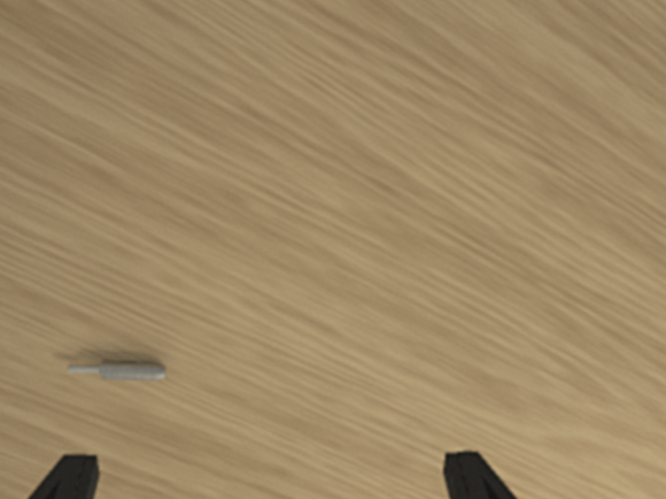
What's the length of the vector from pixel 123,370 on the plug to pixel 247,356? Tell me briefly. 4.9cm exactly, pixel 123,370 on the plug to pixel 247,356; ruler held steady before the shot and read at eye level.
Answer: It's 4.9cm, as stated.
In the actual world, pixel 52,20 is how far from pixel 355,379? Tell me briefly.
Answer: Straight line: 18.3cm.
